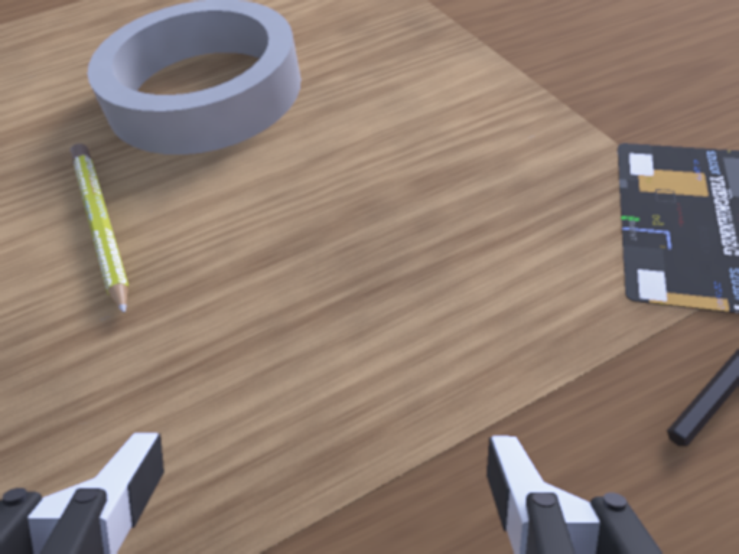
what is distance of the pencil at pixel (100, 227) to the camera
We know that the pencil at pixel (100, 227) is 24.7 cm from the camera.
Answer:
24.7 cm
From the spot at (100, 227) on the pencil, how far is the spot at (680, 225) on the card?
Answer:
22.3 cm
